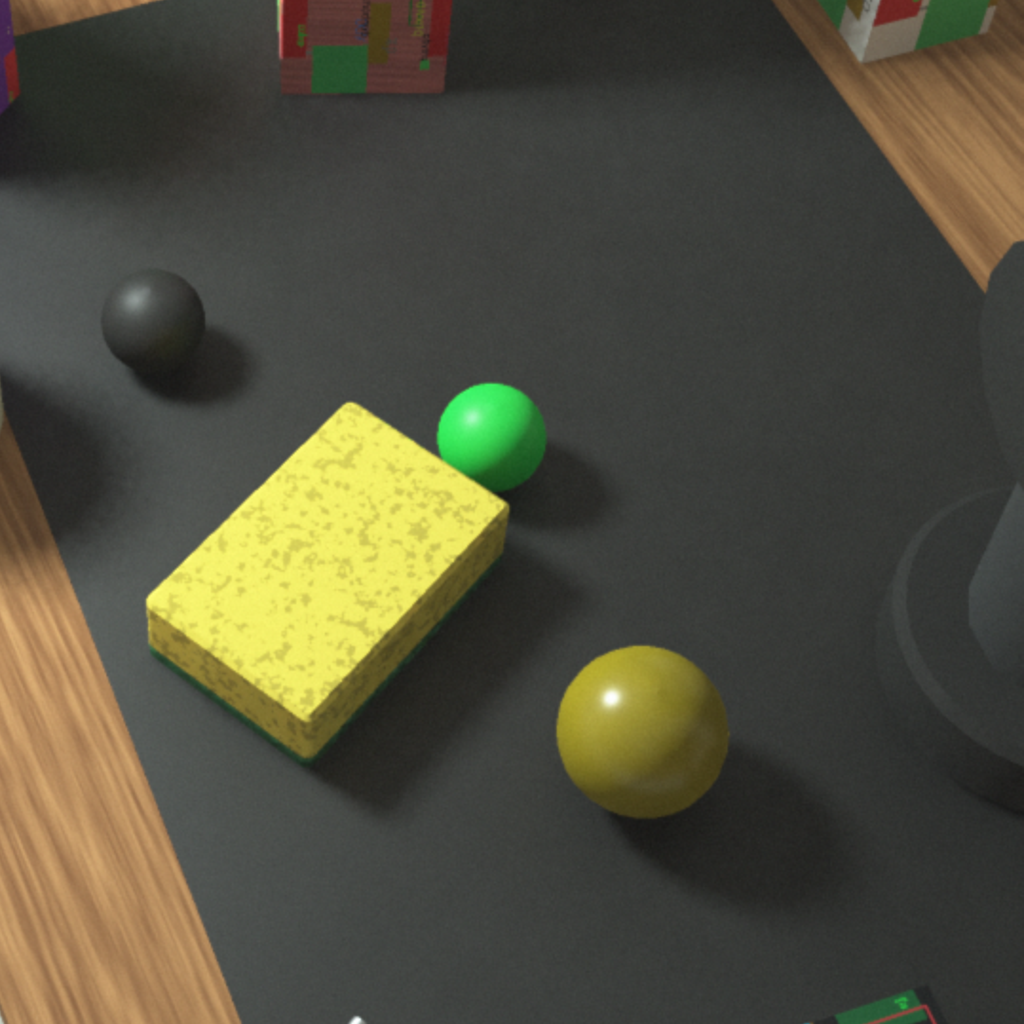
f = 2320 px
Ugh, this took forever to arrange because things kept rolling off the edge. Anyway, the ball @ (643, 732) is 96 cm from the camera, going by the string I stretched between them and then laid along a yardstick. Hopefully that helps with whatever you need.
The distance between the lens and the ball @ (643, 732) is 96 cm.
